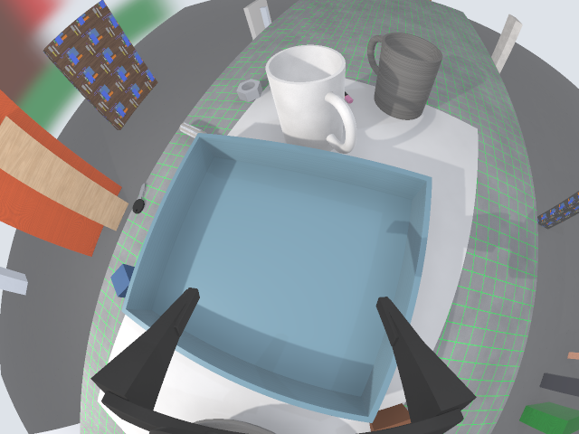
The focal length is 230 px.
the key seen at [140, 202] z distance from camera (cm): 26.7
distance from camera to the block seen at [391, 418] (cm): 12.8
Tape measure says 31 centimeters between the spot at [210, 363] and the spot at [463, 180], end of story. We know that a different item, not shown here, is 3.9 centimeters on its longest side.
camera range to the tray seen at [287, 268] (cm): 20.4
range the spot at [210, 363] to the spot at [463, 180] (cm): 31
